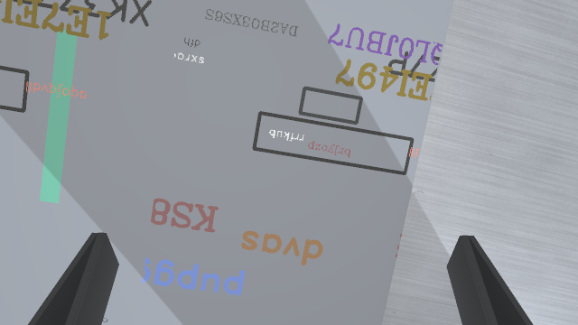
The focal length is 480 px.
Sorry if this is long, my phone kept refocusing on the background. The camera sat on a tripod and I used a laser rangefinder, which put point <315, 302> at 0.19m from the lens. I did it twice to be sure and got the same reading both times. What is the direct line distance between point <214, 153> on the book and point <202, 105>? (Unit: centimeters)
1.8
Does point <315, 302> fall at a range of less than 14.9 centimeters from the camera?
No
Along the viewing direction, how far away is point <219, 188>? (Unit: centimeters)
17.8
